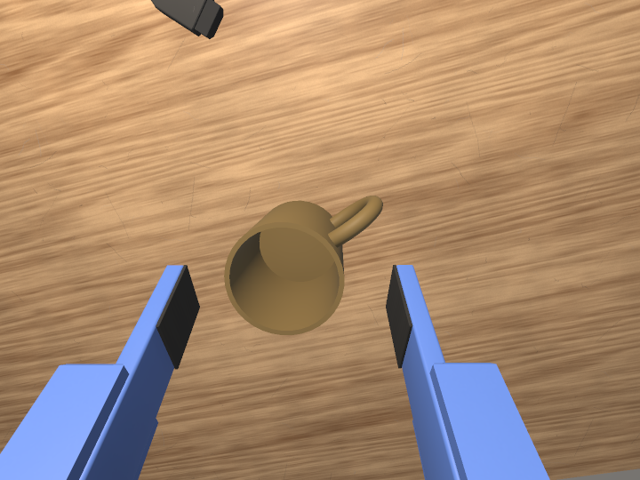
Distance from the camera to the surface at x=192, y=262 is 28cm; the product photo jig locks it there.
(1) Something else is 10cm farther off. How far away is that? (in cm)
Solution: 38
